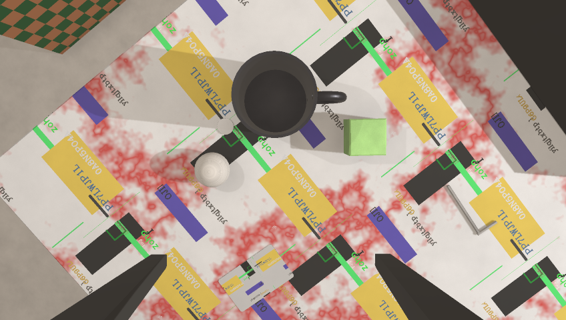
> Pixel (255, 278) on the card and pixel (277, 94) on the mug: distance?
approx. 24.1 cm
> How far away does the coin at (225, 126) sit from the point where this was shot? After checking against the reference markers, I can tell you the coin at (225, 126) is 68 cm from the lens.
68 cm
